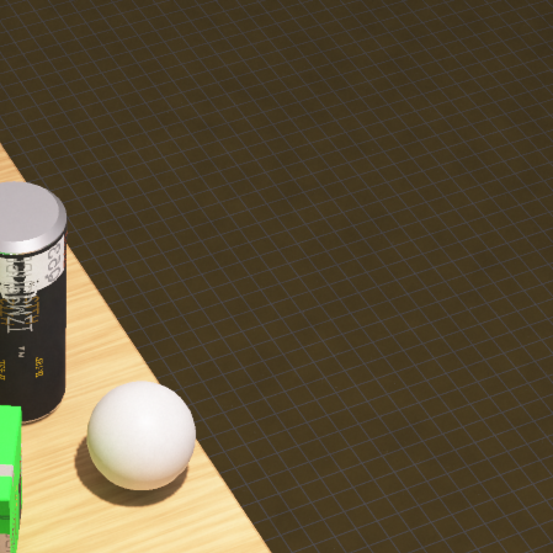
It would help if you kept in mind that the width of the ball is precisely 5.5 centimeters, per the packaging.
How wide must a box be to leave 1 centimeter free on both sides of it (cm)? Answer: 7.5 centimeters.
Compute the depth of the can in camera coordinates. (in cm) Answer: 113.5 centimeters.
